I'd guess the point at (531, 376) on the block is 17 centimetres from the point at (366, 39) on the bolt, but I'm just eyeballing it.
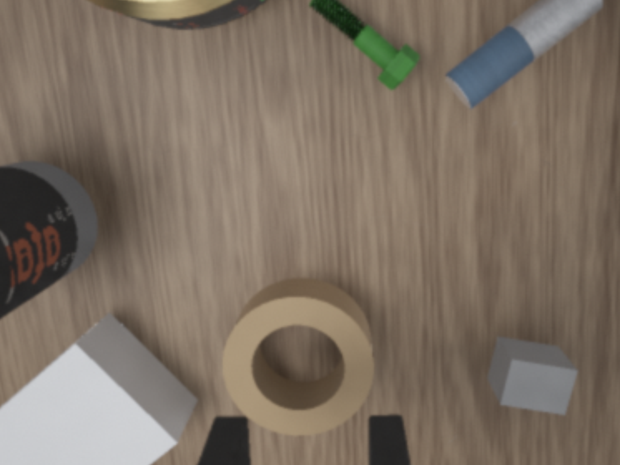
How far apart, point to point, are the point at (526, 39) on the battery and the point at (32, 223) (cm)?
roughly 15.7 centimetres
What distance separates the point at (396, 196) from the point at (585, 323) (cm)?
Looks like 8.6 centimetres.
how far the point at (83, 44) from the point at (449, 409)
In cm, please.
I get 18.6 centimetres.
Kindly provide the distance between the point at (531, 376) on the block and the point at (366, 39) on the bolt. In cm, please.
They're about 12.6 centimetres apart.
